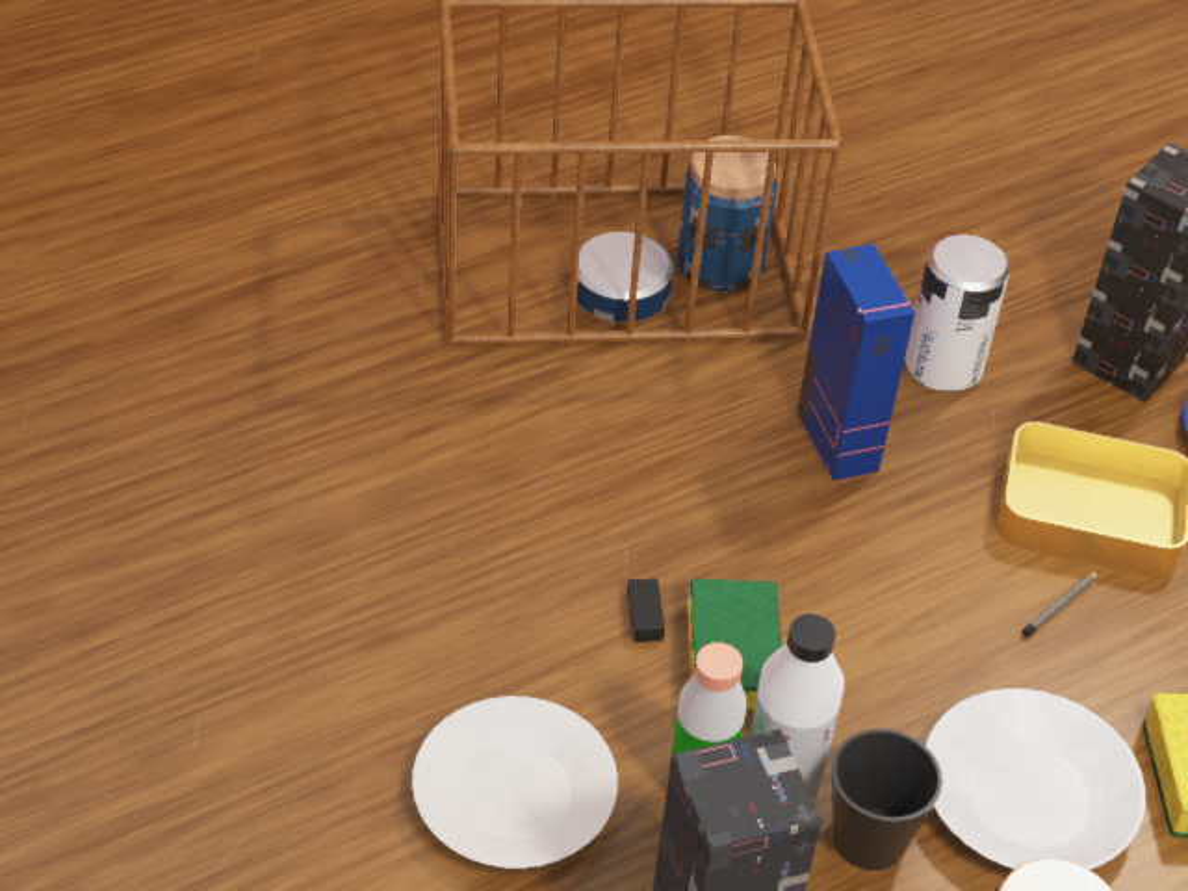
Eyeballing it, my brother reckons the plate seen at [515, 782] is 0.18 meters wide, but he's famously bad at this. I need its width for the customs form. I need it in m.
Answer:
Approximately 0.14 meters.
